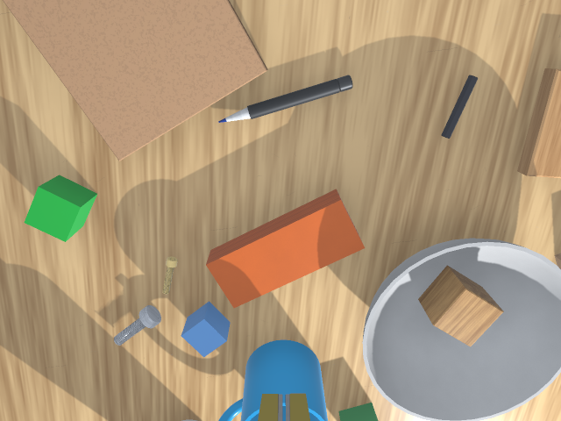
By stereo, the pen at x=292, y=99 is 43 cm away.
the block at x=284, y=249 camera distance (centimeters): 46
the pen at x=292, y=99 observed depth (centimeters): 43
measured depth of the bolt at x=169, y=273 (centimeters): 50
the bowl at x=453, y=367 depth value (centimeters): 53
